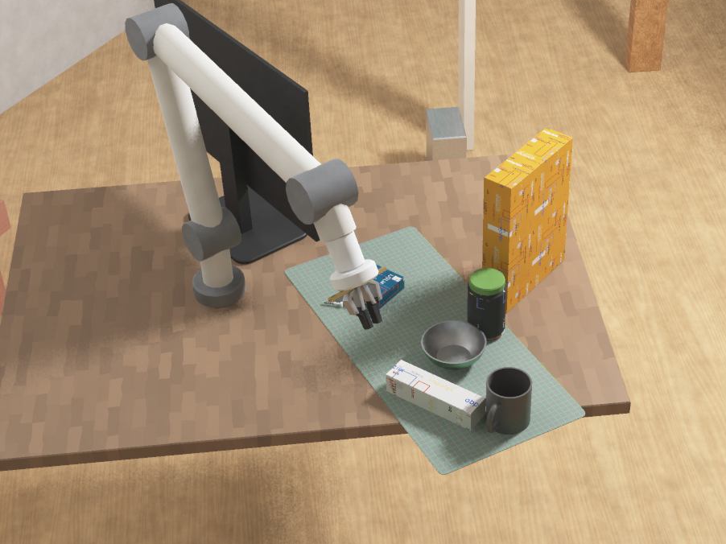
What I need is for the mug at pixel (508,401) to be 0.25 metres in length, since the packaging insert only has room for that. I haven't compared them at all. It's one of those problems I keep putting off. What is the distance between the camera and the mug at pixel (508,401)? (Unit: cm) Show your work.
Actual size ~ 11.3 cm
Edges: (507, 434), (509, 367)
Size in pixels = sqrt((509 - 507)**2 + (434 - 367)**2) = 67 px
Focal length ~ 1370 px
Depth = focal length * actual size / size in pixels = 1370 * 11.3 / 67 = 231.1 cm
